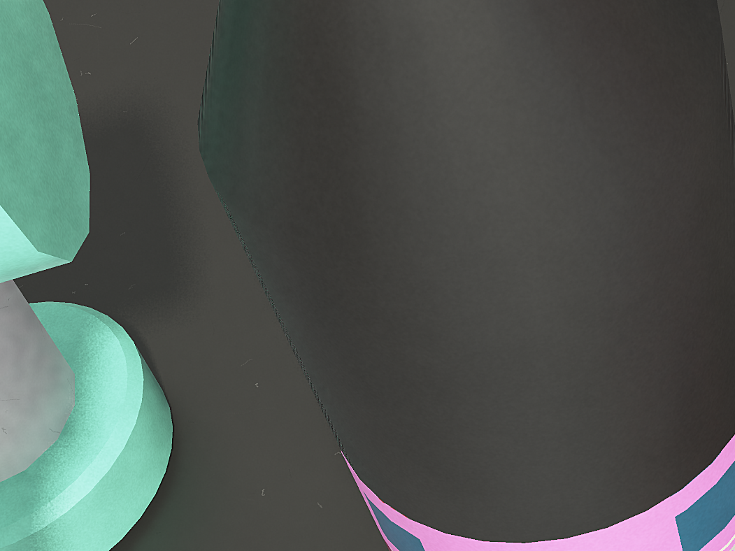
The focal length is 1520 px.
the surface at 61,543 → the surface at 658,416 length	275 millimeters
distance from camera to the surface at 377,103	216 millimeters
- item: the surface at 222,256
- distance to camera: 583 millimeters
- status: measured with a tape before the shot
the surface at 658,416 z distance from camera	259 millimeters
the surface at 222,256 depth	583 millimeters
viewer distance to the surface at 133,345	518 millimeters
